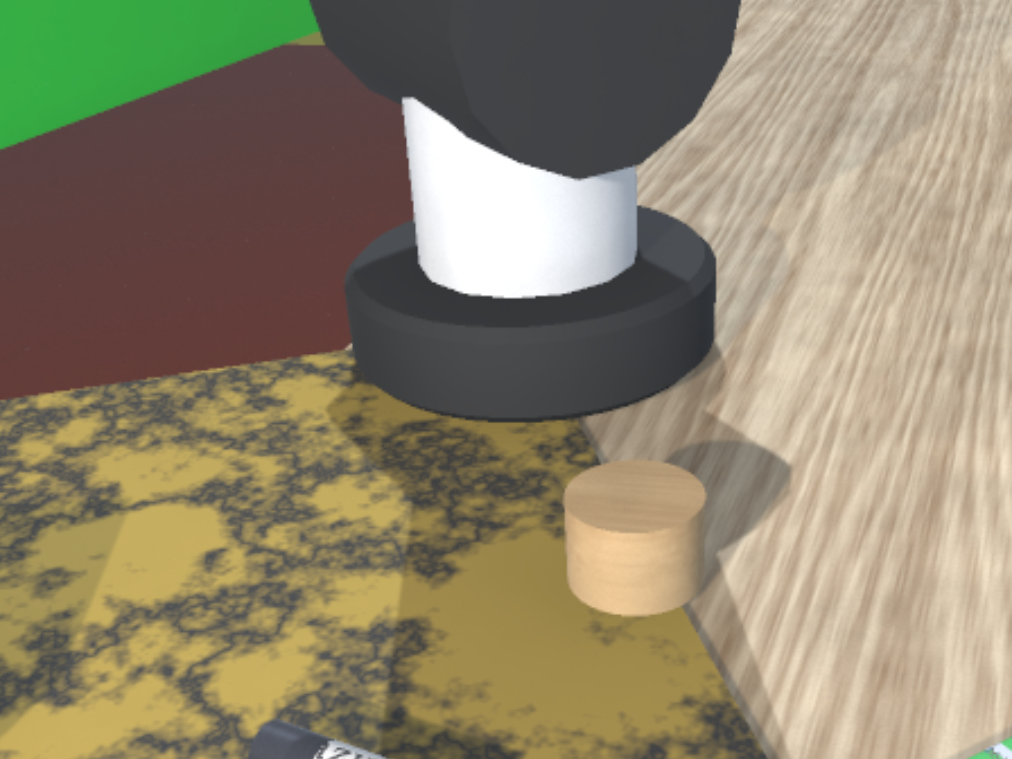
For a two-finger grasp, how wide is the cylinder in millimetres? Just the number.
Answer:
36
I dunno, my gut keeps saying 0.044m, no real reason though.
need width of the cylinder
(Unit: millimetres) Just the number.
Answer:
36
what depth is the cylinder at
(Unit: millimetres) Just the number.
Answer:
346
